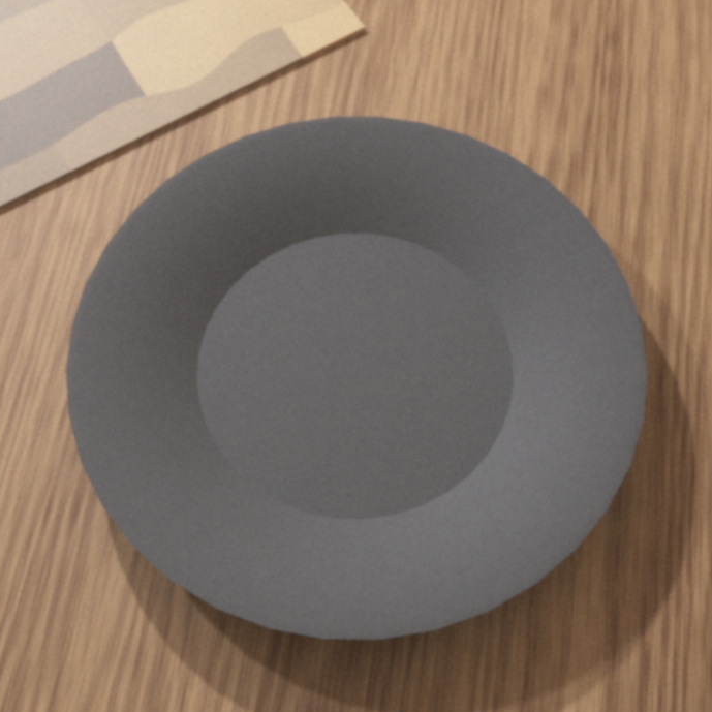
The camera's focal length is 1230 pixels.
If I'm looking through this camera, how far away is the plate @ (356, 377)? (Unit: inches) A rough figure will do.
14

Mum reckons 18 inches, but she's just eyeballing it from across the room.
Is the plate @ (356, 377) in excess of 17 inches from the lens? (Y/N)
N

